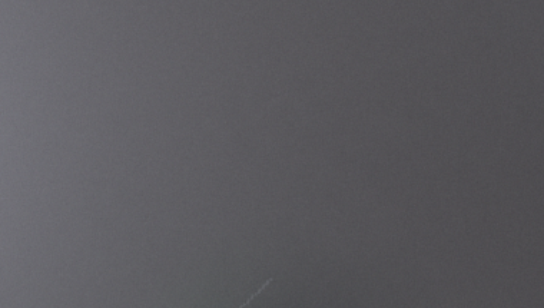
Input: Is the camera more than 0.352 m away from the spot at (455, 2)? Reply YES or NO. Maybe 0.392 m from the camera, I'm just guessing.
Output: NO
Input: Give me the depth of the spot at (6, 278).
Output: 0.245 m
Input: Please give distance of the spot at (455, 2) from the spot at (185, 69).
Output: 0.083 m
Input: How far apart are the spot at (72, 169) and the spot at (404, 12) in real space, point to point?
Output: 0.109 m
